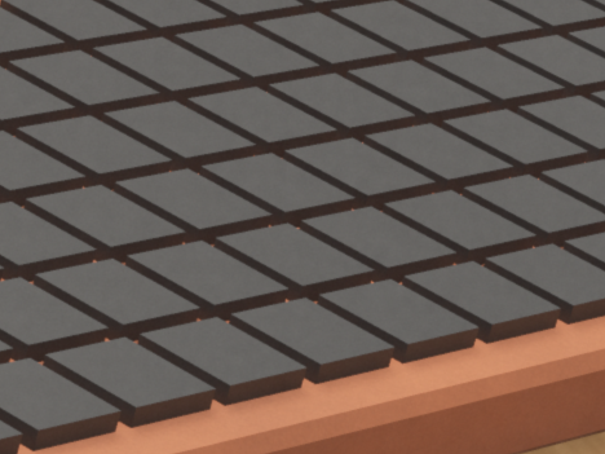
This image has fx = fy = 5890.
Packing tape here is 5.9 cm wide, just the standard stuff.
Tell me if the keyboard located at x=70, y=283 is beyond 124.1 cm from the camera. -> No
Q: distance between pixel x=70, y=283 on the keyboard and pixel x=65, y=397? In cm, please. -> I'd say 3.9 cm.
